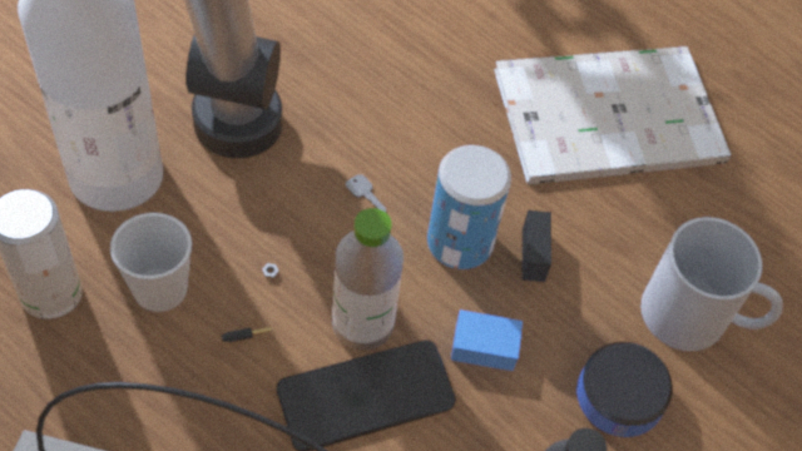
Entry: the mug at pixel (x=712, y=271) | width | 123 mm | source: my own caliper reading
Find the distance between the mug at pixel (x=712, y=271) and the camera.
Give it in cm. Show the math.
True size ~ 12.3 cm (your figure)
Edges: (642, 304), (761, 261)
Apparent size = sqrt((761 - 642)**2 + (304 - 261)**2) = 127 px
Focal length ~ 1140 px
Distance from the camera = focal length * true size / apparent size = 1140 * 12.3 / 127 = 110.4 cm
